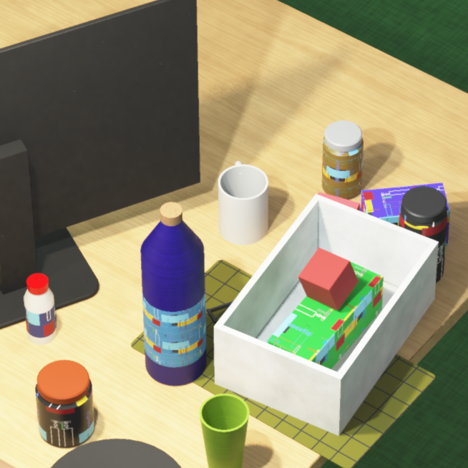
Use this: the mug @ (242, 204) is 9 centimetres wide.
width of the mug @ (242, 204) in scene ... 9 centimetres.
